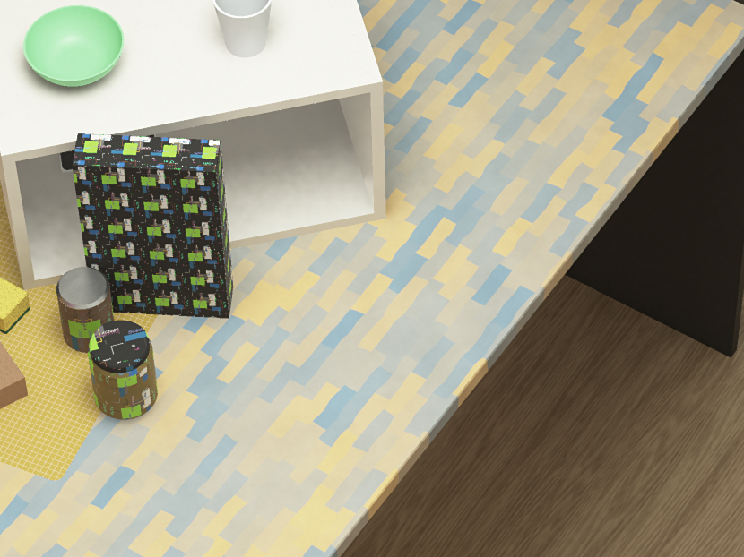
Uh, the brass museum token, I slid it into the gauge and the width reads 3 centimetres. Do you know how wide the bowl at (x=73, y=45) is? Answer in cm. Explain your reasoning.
Depth ≈ 449.5 cm
Edge pixels: (23, 46), (123, 46)
Size in the image = 123 - 23 = 100 px
Focal length ≈ 3260 px
Real size = depth × size in the image / focal length = 449.5 × 100 / 3260 = 13.8 cm
